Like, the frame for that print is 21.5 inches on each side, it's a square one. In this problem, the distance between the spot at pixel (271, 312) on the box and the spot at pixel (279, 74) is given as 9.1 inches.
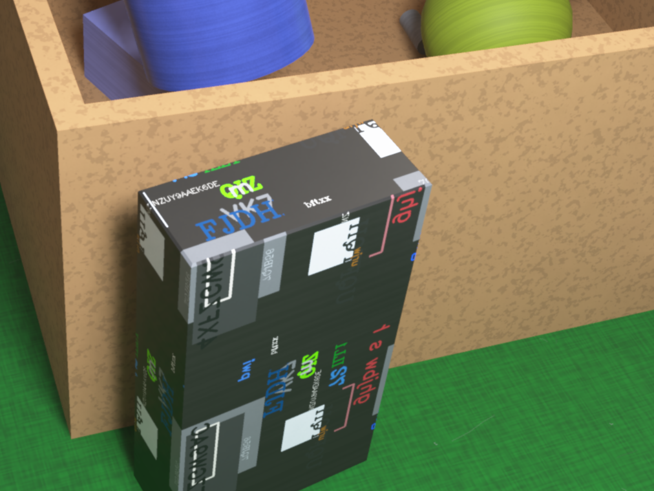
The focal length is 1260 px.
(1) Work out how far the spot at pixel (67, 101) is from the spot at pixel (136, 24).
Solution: Straight line: 5.3 inches.
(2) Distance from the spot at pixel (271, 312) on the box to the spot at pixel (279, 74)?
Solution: 9.1 inches
